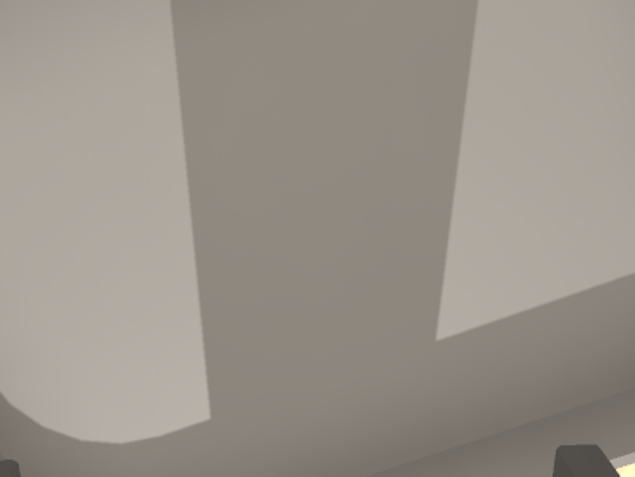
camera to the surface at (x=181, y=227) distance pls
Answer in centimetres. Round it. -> 23 cm
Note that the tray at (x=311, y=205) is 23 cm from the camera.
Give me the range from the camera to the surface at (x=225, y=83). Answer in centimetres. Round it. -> 22 cm
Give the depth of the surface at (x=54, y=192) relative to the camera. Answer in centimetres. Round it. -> 22 cm
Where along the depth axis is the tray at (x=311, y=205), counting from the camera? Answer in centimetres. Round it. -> 23 cm
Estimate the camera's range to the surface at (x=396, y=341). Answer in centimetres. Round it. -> 25 cm
